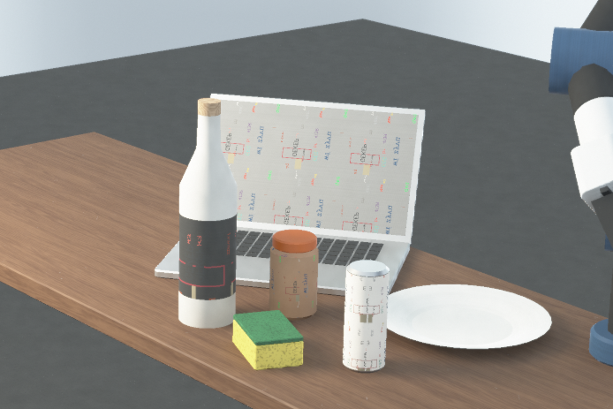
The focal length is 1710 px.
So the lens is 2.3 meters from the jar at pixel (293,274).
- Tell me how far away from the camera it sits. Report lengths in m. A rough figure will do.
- 2.3 meters
